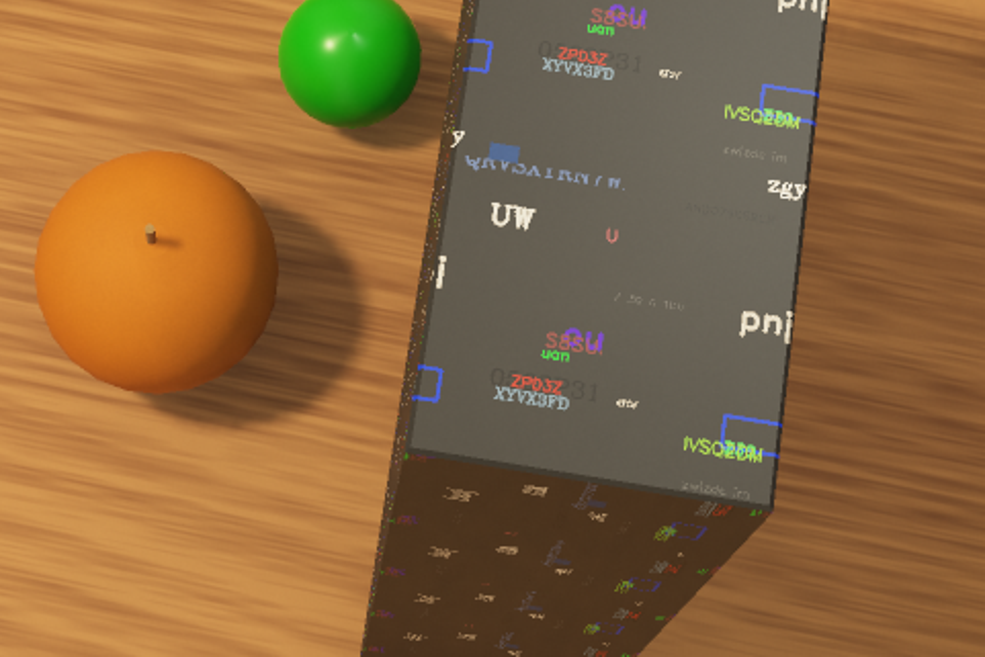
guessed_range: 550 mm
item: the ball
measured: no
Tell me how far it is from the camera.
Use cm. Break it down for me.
Actual size ≈ 3.9 cm
Edge pixels: (299, 106), (399, 7)
Size in pixels = √((399 - 299)² + (106 - 7)²) = 141 px
Focal length ≈ 2650 px
Distance from the camera = focal length · actual size / size in pixels = 2650 · 3.9 / 141 = 73.3 cm
